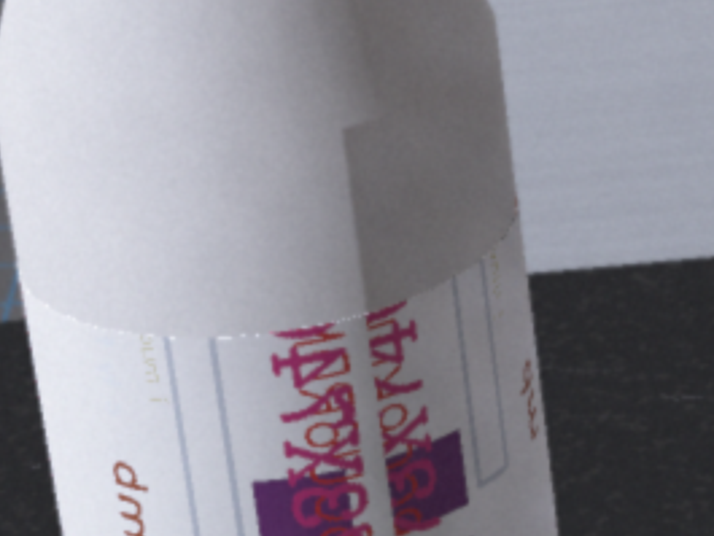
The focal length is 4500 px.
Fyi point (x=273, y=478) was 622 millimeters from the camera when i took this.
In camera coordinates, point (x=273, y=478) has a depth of 622 millimeters.
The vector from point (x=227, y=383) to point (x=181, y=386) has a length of 7 millimeters.
